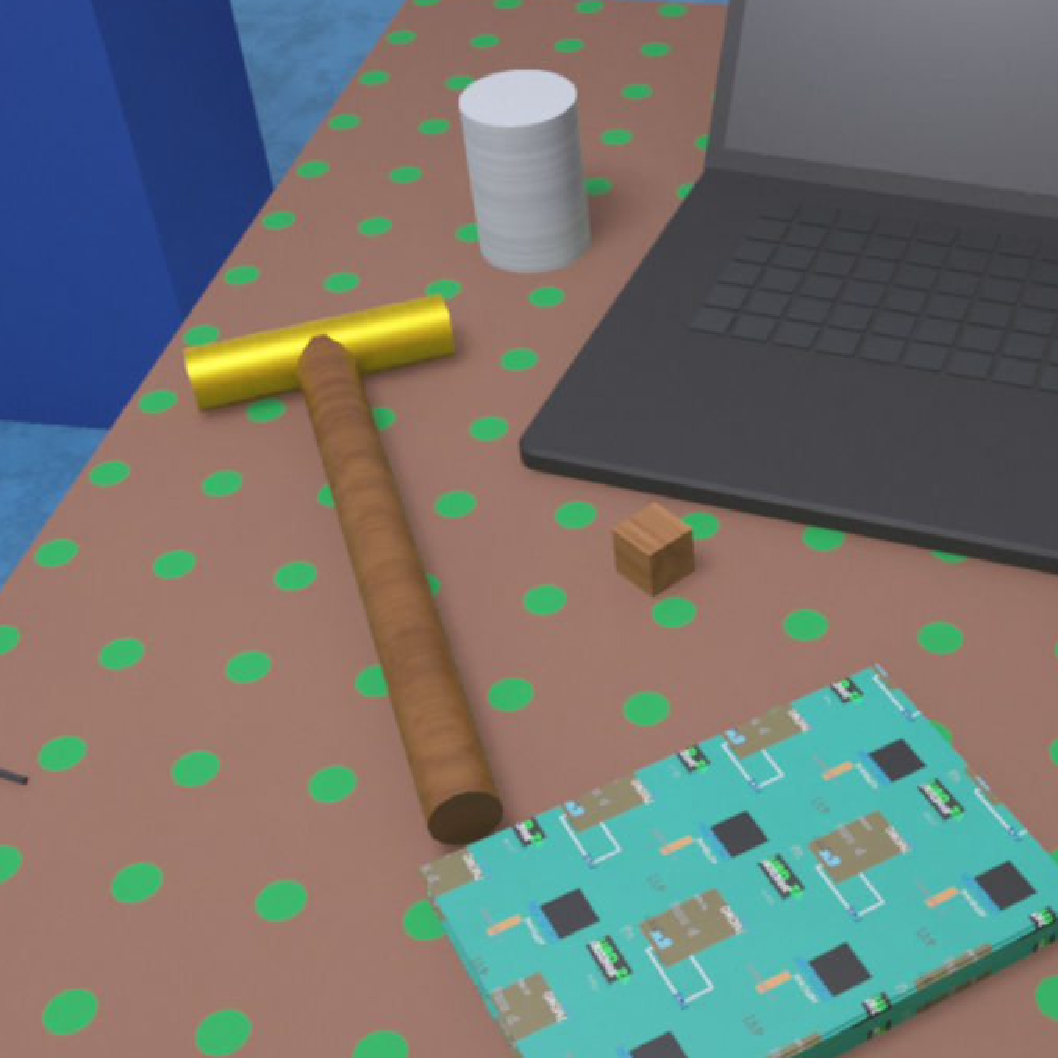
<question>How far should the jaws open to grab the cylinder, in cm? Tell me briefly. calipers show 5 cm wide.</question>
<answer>Width-wise, the cylinder comes in at 5 cm.</answer>
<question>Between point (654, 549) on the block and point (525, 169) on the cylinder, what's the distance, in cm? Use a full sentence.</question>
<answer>Measured in 3D, the distance from point (654, 549) on the block to point (525, 169) on the cylinder is 22.8 cm.</answer>
